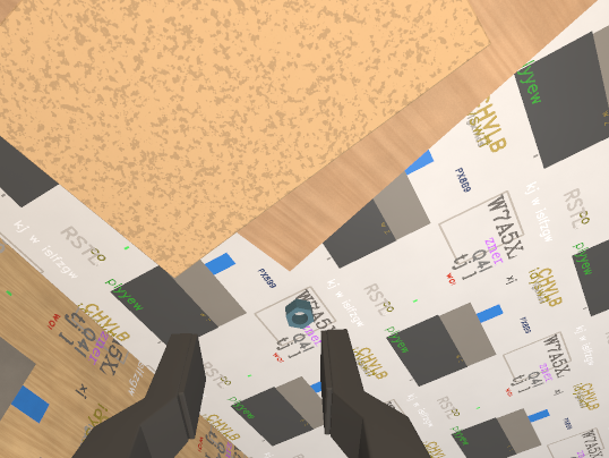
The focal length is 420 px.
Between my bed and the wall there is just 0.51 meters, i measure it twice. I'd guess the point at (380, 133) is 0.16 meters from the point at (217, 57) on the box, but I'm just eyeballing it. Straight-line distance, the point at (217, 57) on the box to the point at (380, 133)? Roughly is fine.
Roughly 0.12 meters
